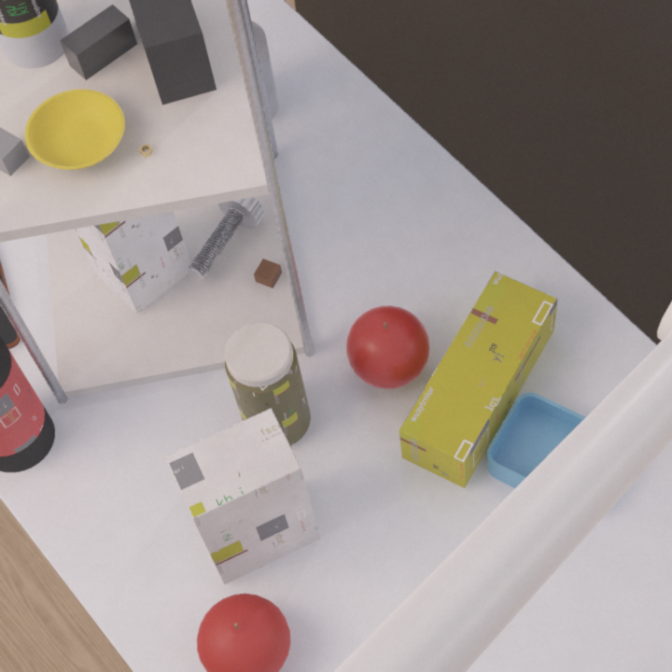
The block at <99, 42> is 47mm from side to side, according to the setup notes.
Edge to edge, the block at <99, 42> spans 47mm.
